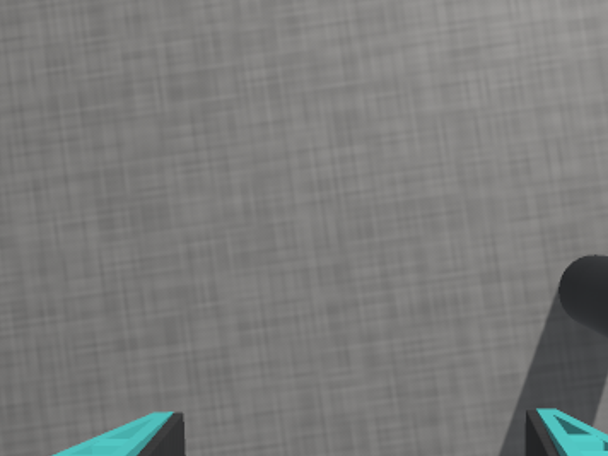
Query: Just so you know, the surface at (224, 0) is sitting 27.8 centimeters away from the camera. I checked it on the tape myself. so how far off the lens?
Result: 27.8 centimeters
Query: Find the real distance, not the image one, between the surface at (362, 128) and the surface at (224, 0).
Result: 8.7 centimeters
